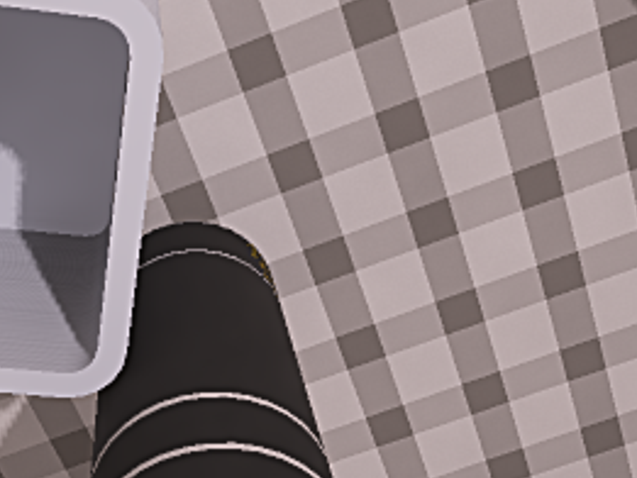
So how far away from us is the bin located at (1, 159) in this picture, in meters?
Approximately 0.245 meters.
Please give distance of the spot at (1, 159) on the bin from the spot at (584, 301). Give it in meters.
About 0.193 meters apart.
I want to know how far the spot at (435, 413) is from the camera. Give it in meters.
I'd estimate 0.314 meters.
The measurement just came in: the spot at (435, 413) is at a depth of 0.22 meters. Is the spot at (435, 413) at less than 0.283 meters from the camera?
Yep.
